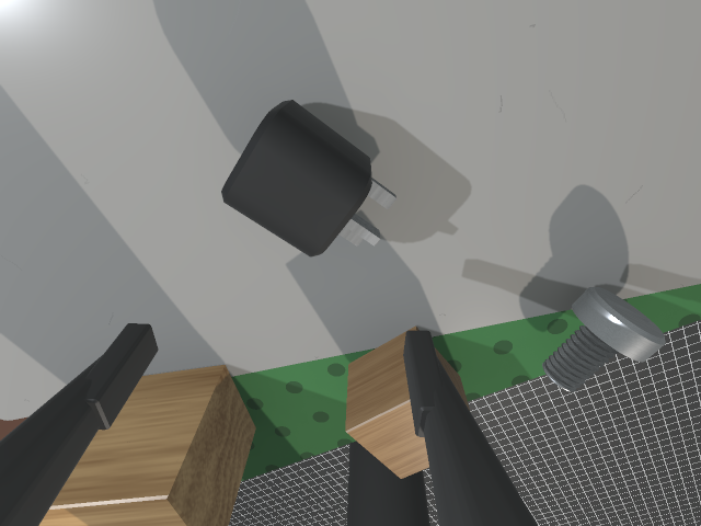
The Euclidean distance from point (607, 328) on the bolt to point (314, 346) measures 0.145 metres.
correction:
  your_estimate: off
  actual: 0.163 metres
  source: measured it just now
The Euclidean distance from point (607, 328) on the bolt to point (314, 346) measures 0.163 metres.
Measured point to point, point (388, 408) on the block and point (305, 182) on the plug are 0.126 metres apart.
